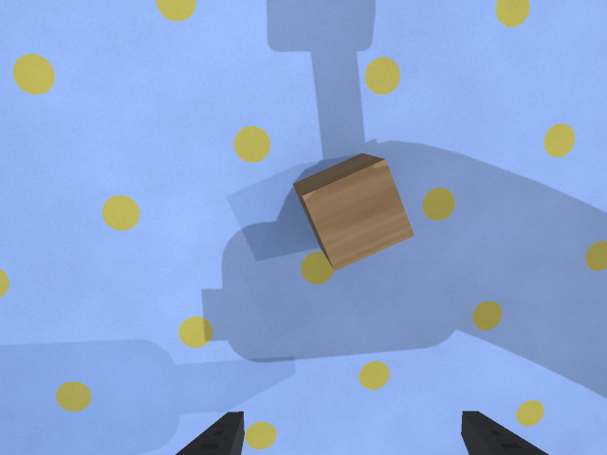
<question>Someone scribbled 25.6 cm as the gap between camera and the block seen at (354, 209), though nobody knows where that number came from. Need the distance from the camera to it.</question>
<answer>Approximately 14.4 cm.</answer>
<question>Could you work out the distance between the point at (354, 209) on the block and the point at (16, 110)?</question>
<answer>Straight line: 11.3 cm.</answer>
